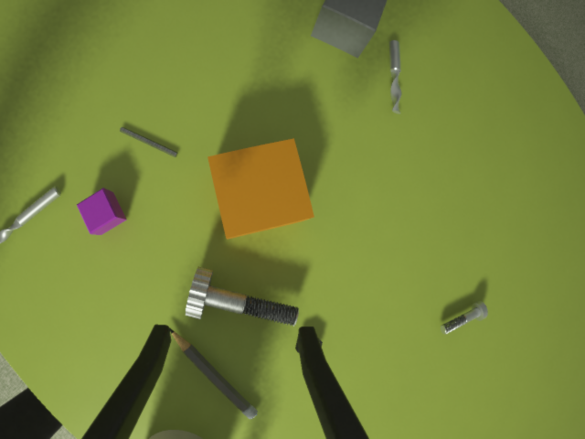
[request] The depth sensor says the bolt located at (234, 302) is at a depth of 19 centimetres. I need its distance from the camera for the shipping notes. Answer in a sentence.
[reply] It's 19 centimetres, as stated.
